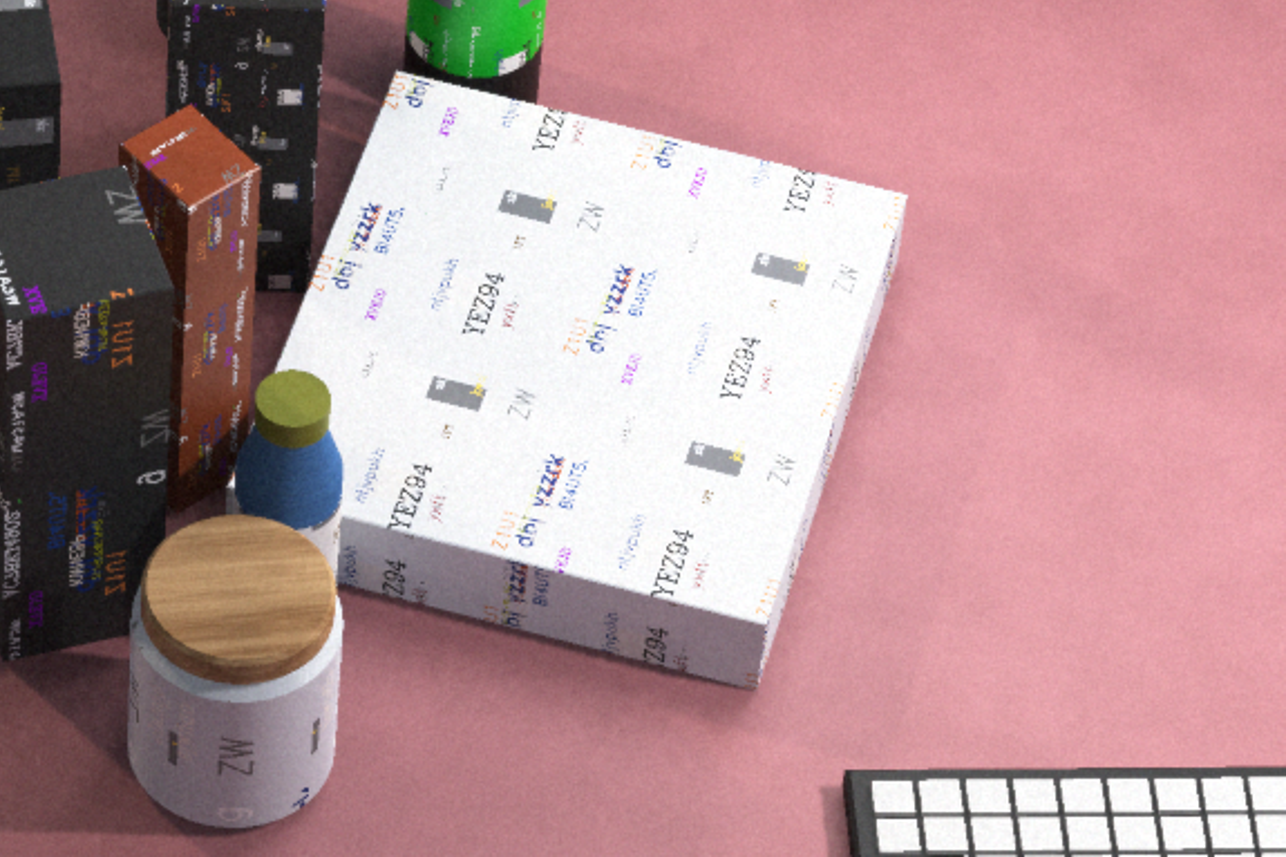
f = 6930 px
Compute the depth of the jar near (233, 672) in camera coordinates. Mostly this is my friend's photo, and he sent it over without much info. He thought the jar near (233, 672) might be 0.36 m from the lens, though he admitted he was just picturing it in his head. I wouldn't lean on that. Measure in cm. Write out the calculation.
Actual size ≈ 8.2 cm
Opposite edges: (129, 667), (337, 674)
Size in pixels = sqrt((337 - 129)^2 + (674 - 667)^2) = 208 px
Depth = focal length * actual size / size in pixels = 6930 * 8.2 / 208 = 273.2 cm
